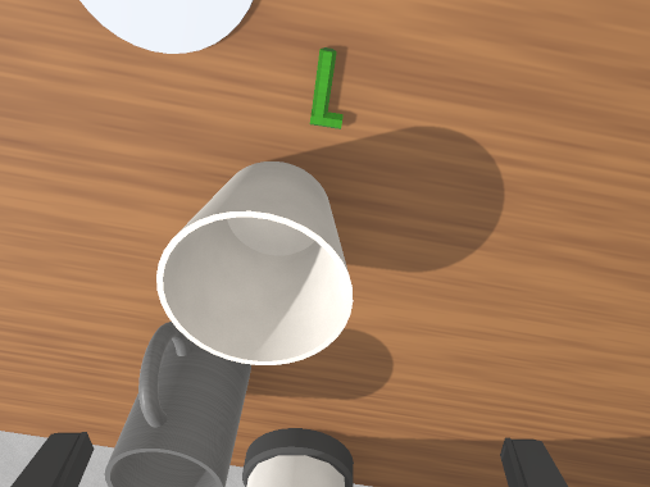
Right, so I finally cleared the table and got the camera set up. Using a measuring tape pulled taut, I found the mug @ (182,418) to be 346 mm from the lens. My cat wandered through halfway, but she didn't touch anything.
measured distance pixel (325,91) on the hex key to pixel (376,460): 352 mm
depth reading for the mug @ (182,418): 346 mm
